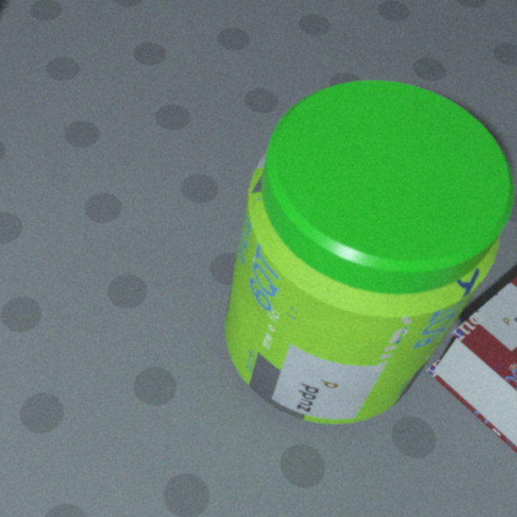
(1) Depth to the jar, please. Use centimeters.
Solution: 20.6
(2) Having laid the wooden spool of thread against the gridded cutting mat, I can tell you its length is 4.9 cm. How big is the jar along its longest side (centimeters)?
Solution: 11.4
